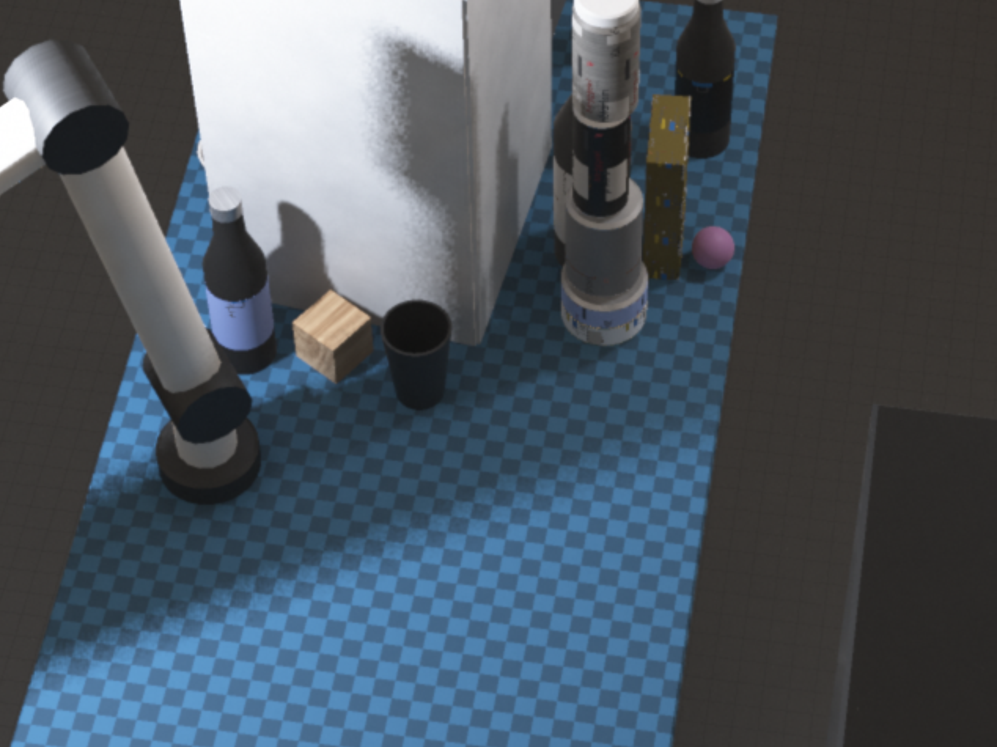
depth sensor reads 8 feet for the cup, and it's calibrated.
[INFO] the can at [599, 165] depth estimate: 7.6 feet.
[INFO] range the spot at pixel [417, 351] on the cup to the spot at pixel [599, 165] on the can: 0.8 feet.
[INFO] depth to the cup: 8 feet.
